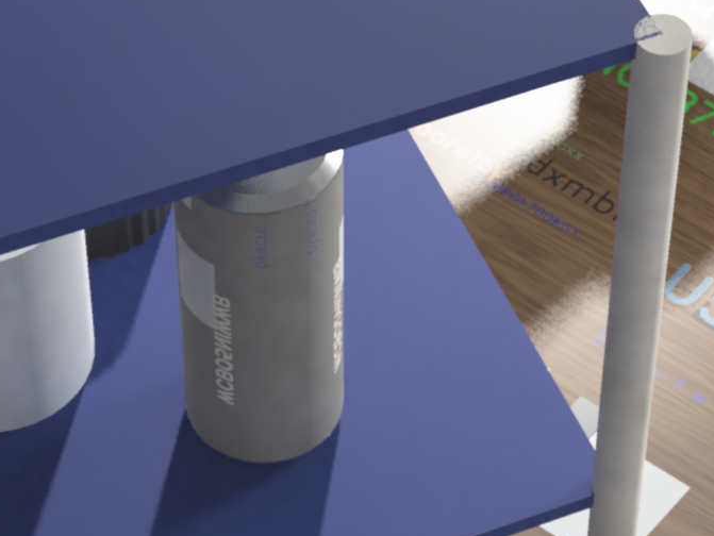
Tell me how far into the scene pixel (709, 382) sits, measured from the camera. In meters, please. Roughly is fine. 1.42
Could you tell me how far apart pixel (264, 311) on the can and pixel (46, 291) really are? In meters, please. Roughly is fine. 0.08
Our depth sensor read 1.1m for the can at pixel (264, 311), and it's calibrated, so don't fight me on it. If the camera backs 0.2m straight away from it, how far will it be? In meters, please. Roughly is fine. 1.3
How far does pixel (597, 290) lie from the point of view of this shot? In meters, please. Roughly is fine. 1.52
